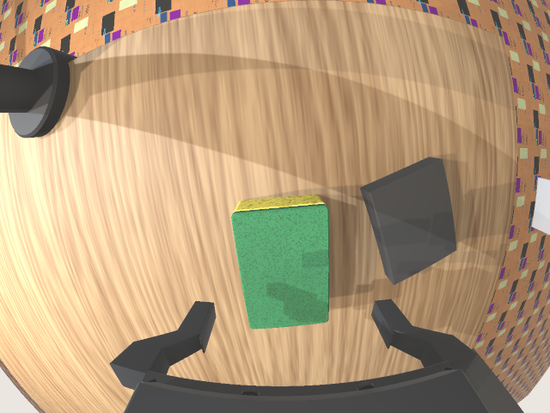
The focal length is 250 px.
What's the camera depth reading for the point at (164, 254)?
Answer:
19.2 cm
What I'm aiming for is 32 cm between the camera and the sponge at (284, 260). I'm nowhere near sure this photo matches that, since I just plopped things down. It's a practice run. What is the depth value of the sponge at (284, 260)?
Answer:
15.5 cm
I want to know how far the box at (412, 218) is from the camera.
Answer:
16.6 cm
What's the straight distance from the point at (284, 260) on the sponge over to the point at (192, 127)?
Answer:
11.2 cm
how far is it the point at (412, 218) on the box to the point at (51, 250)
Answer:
34.9 cm
